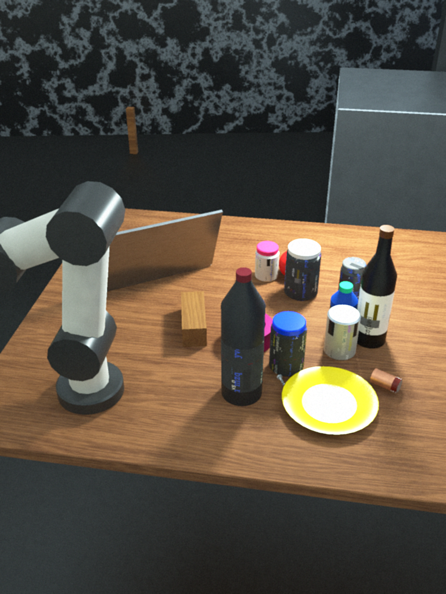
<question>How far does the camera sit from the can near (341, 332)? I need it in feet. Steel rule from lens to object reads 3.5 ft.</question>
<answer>3.5 ft</answer>
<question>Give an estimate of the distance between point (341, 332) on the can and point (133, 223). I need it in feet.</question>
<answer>~2.1 ft</answer>
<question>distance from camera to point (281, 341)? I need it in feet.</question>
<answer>~3.4 ft</answer>
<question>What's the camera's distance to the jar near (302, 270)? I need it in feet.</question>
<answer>~3.9 ft</answer>
